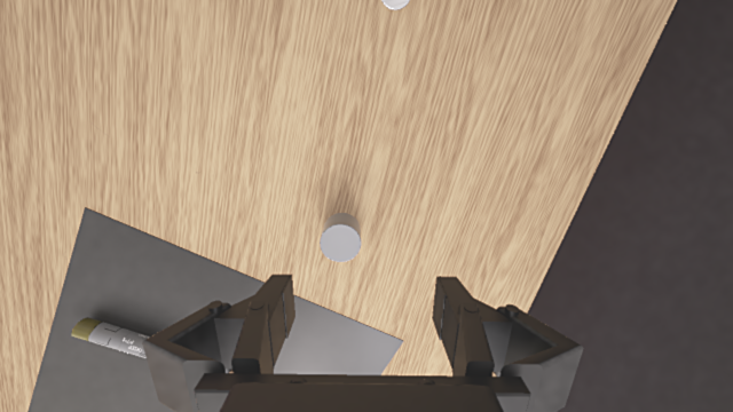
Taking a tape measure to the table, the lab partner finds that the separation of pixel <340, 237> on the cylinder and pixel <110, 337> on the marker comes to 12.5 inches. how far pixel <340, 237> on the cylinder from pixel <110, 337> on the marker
12.5 inches

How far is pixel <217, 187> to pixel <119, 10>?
7.2 inches

